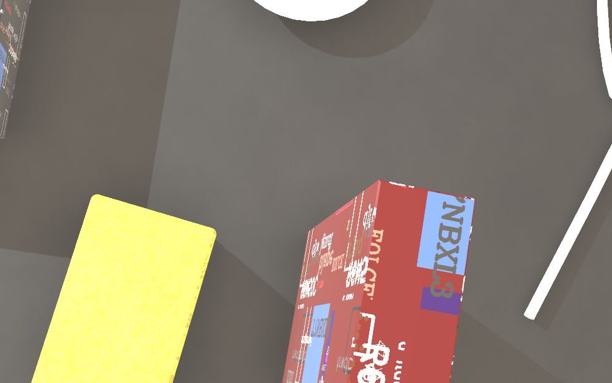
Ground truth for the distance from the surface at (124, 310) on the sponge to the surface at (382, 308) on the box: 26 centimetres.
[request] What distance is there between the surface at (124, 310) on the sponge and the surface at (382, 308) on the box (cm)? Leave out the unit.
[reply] 26
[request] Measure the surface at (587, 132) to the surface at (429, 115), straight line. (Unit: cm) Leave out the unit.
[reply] 14.4
